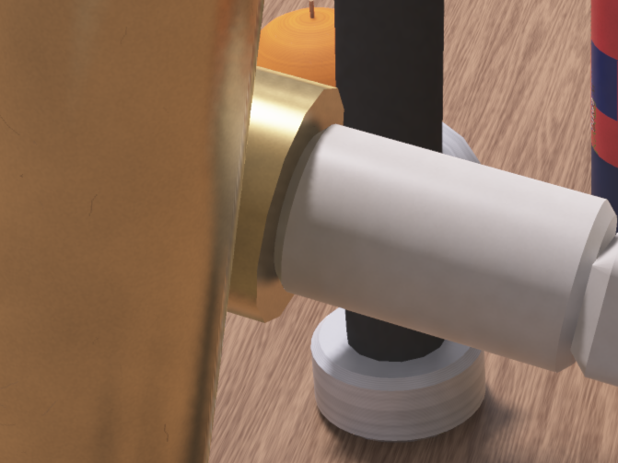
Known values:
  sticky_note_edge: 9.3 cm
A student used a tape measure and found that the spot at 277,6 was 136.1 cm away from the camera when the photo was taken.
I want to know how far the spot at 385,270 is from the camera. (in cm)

50.6

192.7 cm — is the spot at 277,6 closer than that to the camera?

Yes.

